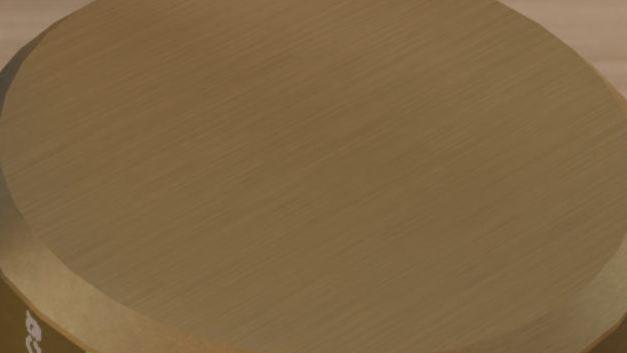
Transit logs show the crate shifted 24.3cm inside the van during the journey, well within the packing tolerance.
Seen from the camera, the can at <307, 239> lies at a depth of 28.3cm.
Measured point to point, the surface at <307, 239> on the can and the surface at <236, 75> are 3.1cm apart.
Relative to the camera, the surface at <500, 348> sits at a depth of 27.3cm.
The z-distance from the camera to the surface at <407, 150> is 29.7cm.
